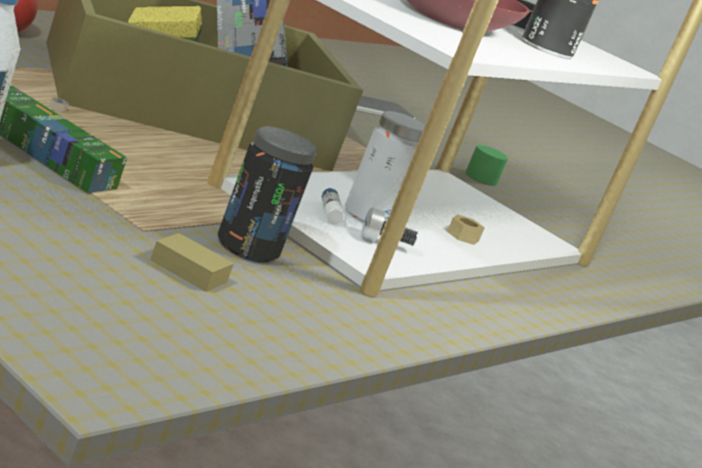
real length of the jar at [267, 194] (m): 0.14
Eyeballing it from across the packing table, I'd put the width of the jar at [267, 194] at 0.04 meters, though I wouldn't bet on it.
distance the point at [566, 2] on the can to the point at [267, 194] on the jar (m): 0.45
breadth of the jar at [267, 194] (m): 0.07
